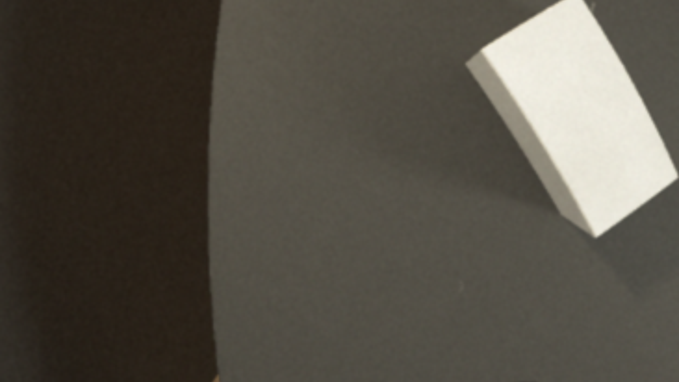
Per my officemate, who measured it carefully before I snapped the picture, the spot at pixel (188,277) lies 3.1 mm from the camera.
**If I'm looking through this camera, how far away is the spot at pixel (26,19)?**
Its depth is about 406 mm.

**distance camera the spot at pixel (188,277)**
Roughly 925 mm. The 3.1 mm figure must have the wrong number or unit.

